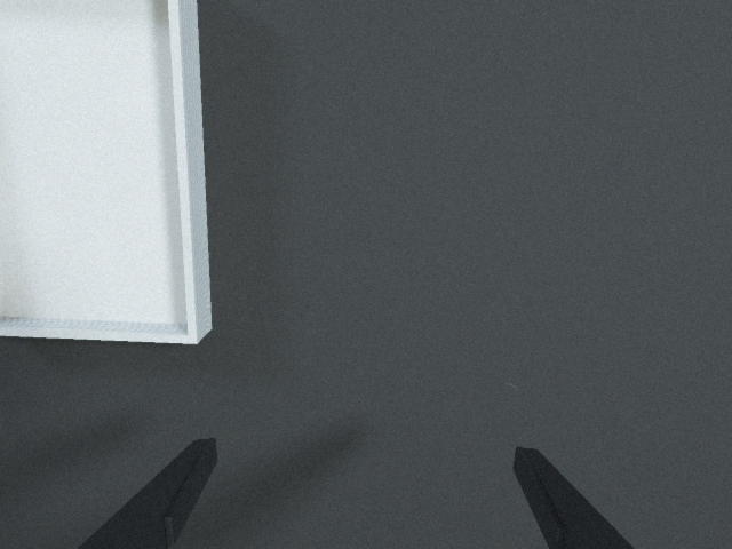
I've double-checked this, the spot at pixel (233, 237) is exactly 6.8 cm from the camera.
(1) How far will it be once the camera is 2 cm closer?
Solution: 4.8 cm
